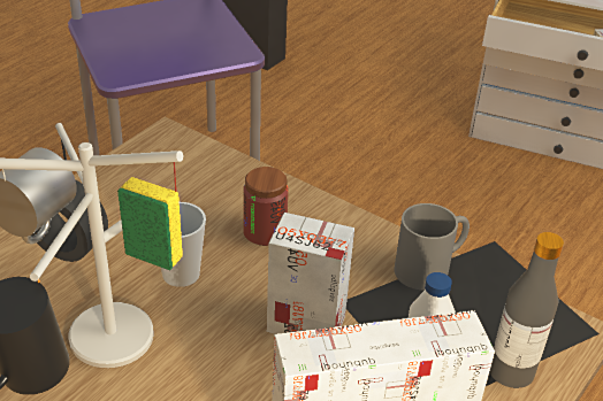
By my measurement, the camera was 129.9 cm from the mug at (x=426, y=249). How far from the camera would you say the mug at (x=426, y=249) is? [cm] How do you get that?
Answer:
Distance = 129.9 cm (your figure)
No estimate is needed, so the answer is 129.9 cm.
